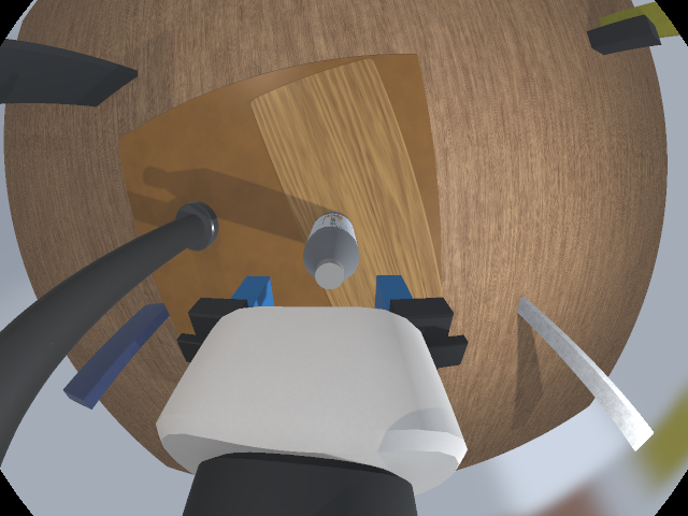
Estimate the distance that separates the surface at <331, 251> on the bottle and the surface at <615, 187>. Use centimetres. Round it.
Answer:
Approx. 277 centimeters
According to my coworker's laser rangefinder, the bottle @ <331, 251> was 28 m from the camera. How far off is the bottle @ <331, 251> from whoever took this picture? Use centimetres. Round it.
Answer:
That 28 m doesn't fit this picture. I'd estimate 28 centimeters.
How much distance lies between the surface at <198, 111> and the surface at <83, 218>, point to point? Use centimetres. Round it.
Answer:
Approx. 215 centimeters
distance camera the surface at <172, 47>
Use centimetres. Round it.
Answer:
Approx. 92 centimeters
